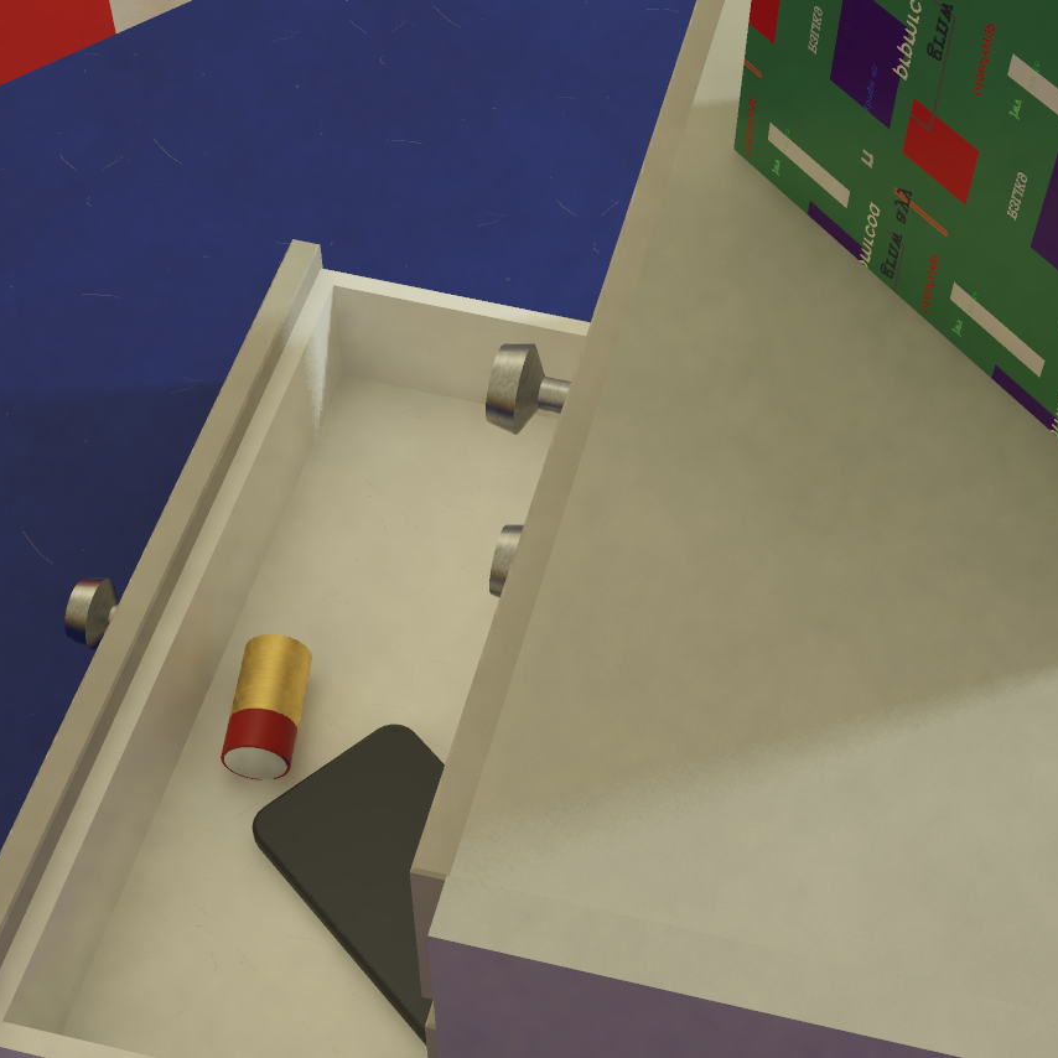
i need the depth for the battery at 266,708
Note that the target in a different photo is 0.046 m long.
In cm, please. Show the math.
Actual size ≈ 5.6 cm
Opposite edges: (251, 778), (283, 636)
Size in the image = √((283 - 251)² + (778 - 636)²) = 146 px
Focal length ≈ 1930 px
Depth = focal length · actual size / size in the image = 1930 · 5.6 / 146 = 74.0 cm
